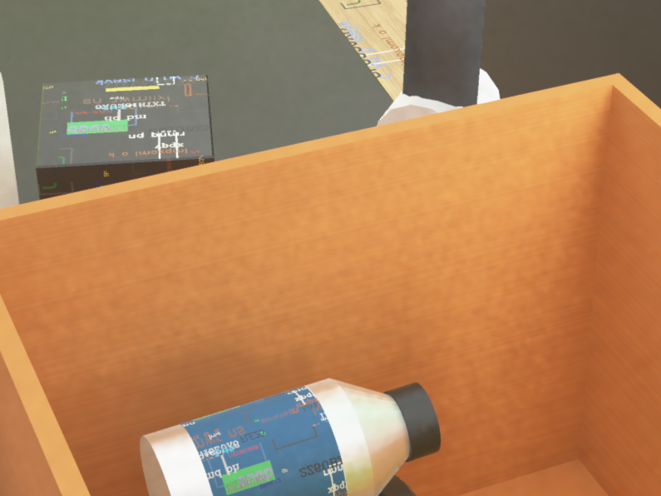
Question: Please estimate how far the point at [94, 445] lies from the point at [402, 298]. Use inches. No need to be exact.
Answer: 6 in

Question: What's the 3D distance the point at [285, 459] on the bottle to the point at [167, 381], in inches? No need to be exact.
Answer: 4 in

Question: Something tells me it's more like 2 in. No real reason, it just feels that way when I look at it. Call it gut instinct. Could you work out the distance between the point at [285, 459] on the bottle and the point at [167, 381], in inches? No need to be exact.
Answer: 4 in

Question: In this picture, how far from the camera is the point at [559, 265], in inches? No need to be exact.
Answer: 32 in

